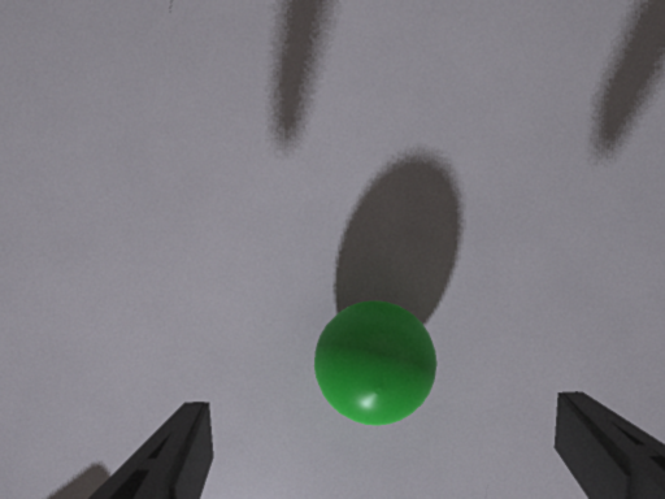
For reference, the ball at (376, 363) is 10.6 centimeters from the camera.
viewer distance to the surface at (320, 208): 12.3 centimeters
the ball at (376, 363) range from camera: 10.6 centimeters
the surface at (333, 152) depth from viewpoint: 12 centimeters
